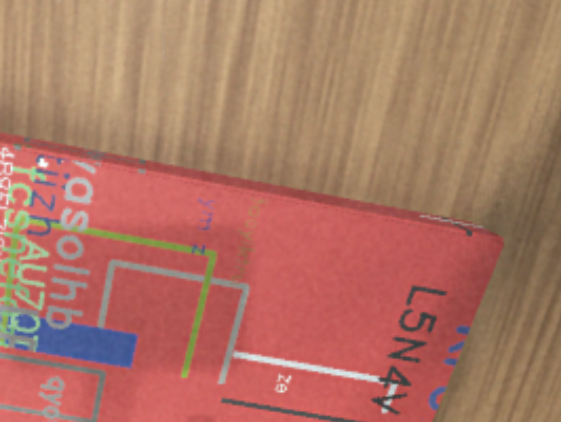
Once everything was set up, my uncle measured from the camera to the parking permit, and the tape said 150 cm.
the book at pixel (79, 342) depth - 15.6 cm.
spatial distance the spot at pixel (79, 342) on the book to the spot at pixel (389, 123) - 10.7 cm.
